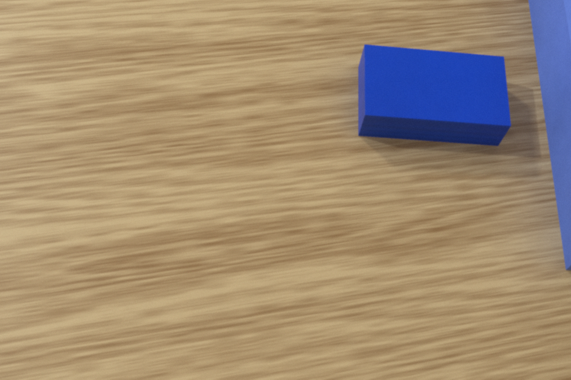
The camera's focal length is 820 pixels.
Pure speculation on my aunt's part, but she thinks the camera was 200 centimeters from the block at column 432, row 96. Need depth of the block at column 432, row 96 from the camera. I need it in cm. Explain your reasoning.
Actual span ~ 7.6 cm
Edge pixels: (358, 89), (508, 100)
Span in the image = sqrt((508 - 358)**2 + (100 - 89)**2) = 150 px
Distance from the camera = focal length * actual span / span in the image = 820 * 7.6 / 150 = 41.5 cm
